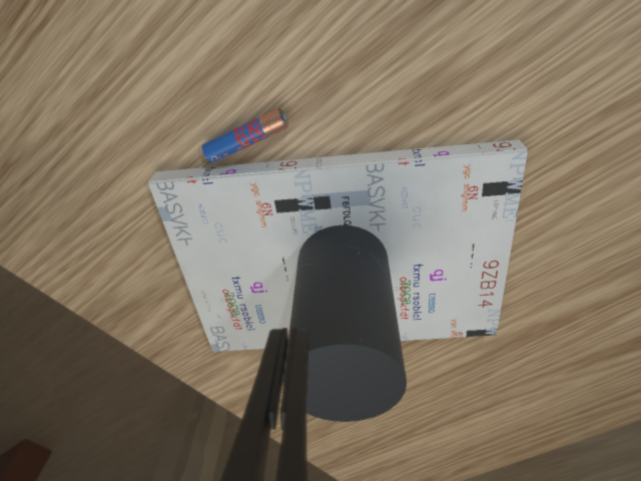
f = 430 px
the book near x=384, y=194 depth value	22.5cm.
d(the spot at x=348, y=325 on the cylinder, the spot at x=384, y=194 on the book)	7.9cm.
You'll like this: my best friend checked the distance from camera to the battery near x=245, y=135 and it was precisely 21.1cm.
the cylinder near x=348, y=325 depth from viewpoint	17.6cm.
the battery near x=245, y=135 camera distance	21.1cm.
